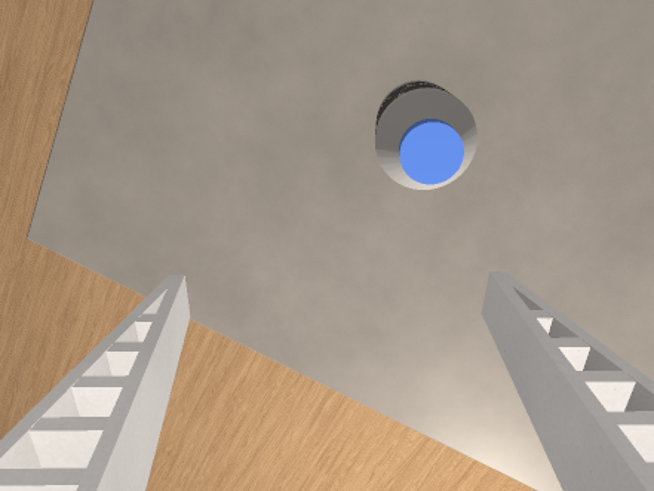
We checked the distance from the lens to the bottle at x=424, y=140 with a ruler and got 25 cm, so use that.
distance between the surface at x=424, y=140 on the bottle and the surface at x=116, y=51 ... 24 cm
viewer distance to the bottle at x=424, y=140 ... 25 cm
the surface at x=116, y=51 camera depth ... 36 cm
